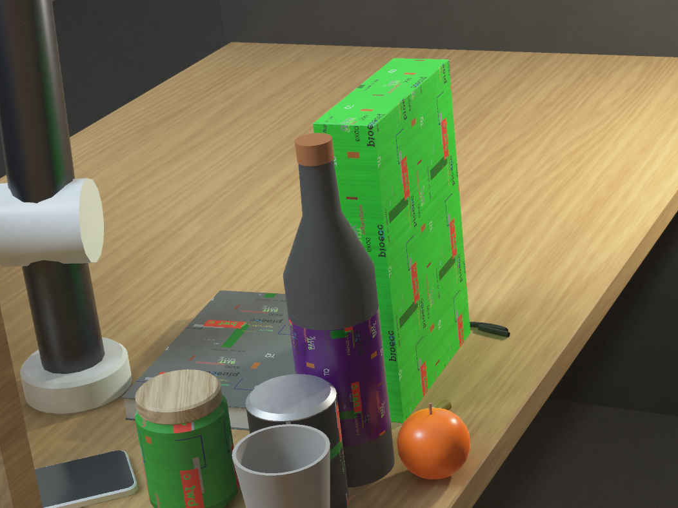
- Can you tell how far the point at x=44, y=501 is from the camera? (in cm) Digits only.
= 134.5
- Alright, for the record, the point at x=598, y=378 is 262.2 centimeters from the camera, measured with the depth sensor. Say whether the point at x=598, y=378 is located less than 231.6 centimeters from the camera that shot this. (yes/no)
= no
